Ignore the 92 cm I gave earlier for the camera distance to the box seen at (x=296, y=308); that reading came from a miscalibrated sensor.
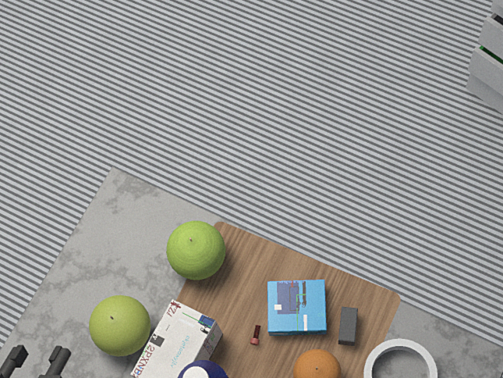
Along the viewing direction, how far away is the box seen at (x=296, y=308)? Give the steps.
Physical size: about 7.8 cm
Edges: (267, 308), (324, 306)
Size in pixels = sqrt((324 - 267)^2 + (308 - 306)^2) = 57 px
Focal length: about 790 px
Distance = focal length * physical size / size in pixels = 790 * 7.8 / 57 = 108.1 cm
